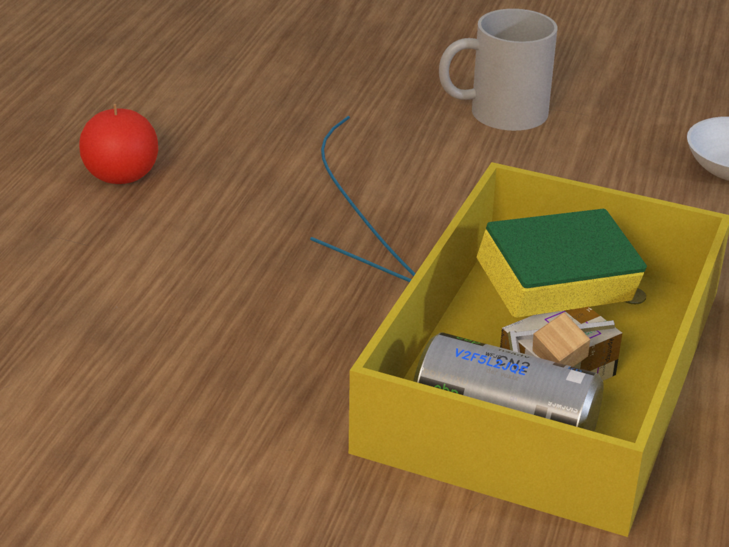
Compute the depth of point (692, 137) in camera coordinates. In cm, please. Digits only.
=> 131
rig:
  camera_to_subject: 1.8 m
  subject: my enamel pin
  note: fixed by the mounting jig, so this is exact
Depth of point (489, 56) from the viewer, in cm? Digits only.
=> 133.2
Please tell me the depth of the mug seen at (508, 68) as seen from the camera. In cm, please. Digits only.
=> 132.8
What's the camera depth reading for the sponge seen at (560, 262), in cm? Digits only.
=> 103.3
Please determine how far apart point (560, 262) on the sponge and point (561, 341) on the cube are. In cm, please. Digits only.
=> 7.8
